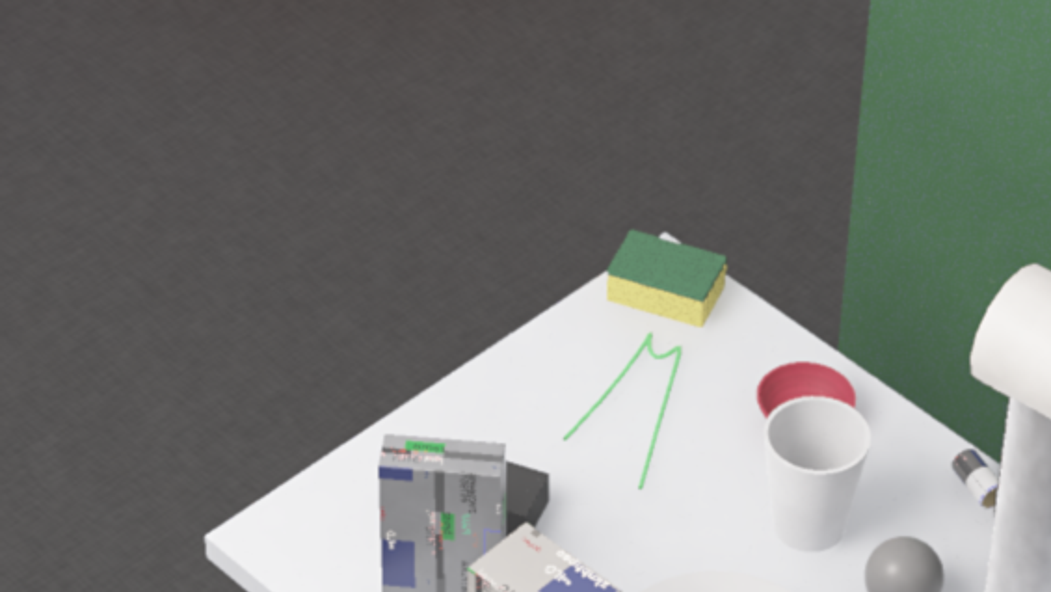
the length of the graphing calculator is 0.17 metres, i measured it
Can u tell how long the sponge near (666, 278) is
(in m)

0.1 metres

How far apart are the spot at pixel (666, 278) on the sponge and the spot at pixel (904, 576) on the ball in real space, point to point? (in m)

0.42 metres

